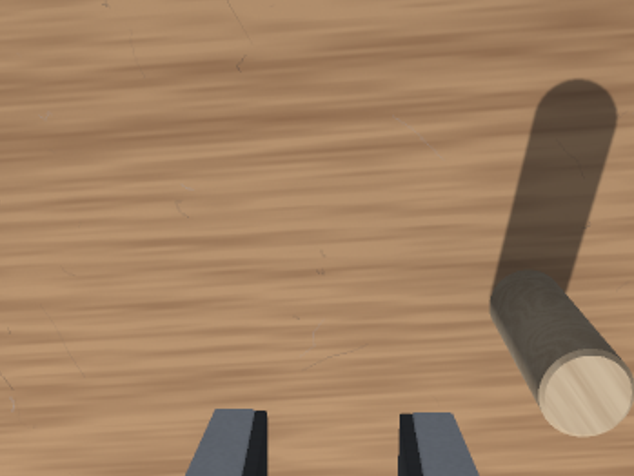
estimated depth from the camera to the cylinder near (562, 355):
0.206 metres
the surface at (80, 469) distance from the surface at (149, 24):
0.149 metres
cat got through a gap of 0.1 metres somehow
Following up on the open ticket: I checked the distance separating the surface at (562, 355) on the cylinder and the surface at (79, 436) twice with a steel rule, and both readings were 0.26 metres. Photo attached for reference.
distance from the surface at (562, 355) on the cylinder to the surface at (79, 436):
0.26 metres
